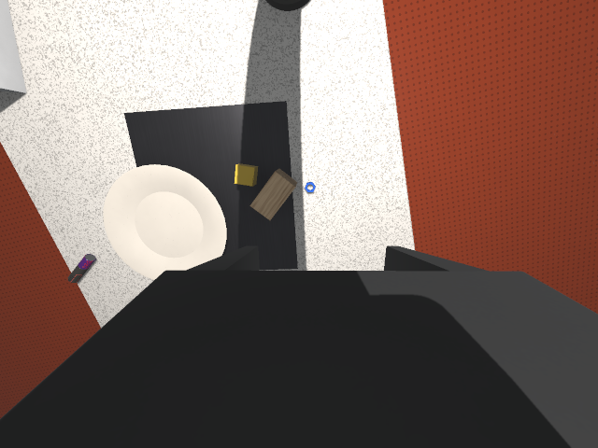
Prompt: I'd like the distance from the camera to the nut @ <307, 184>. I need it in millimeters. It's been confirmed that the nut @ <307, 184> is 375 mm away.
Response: 375 mm

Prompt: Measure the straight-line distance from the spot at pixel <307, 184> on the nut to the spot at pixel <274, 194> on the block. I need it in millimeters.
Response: 64 mm

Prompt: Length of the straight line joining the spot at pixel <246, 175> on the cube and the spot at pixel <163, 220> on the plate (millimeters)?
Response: 163 mm

